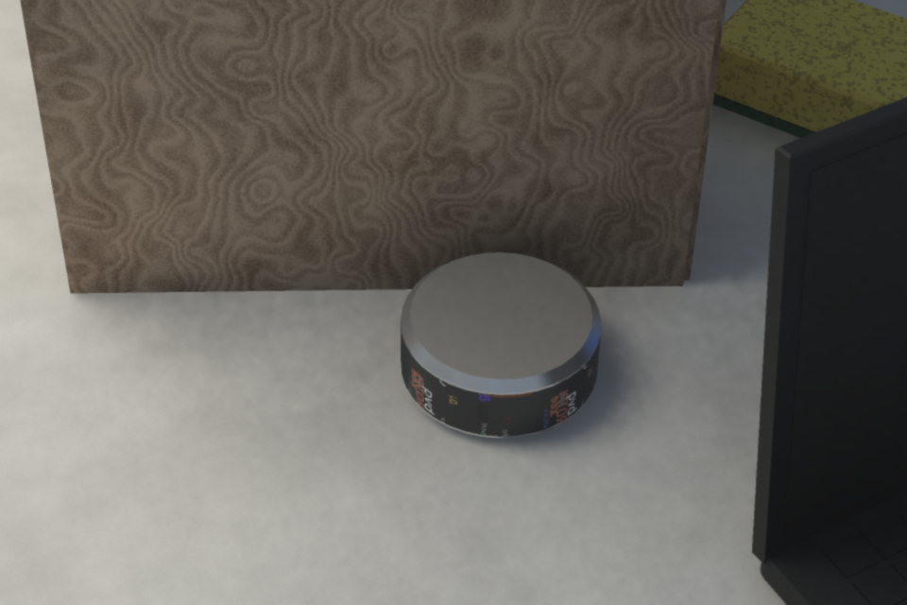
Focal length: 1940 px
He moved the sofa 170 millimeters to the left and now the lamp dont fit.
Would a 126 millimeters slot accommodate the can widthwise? Yes
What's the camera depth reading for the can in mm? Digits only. 806
